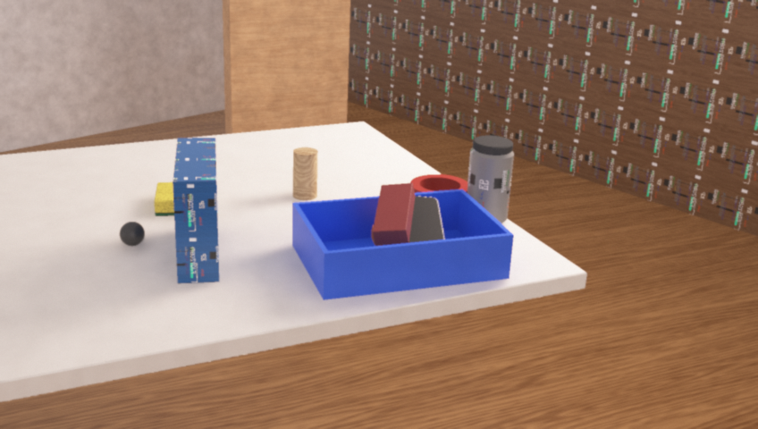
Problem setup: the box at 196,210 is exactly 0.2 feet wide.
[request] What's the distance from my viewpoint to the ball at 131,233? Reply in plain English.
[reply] That's 4.7 feet.
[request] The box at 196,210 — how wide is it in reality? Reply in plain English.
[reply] 0.2 feet wide.
